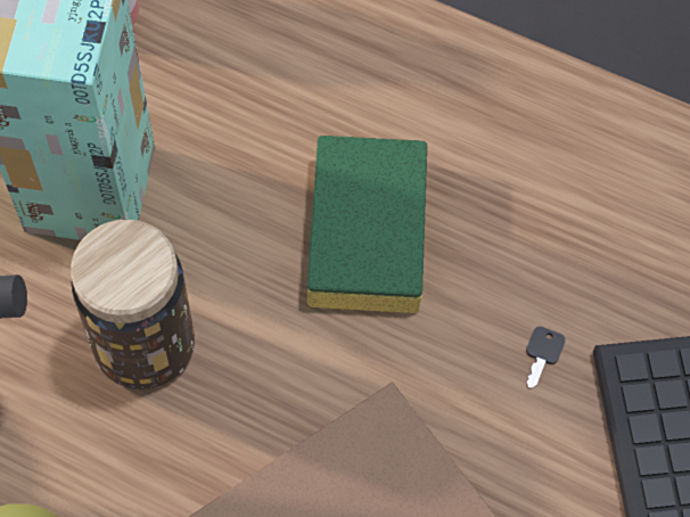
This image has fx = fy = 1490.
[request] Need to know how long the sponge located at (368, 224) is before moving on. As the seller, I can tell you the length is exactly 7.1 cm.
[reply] 7.1 cm
